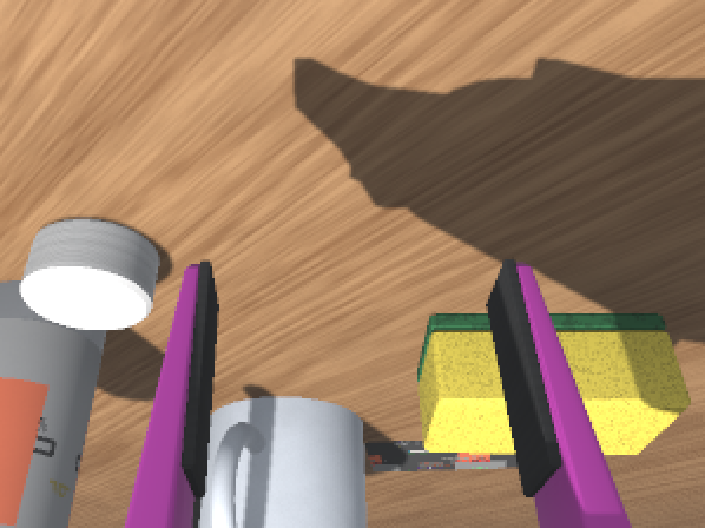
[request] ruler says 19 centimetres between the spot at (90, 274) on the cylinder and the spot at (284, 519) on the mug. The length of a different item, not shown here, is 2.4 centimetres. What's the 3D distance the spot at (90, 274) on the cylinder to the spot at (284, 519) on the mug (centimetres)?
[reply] 19 centimetres.
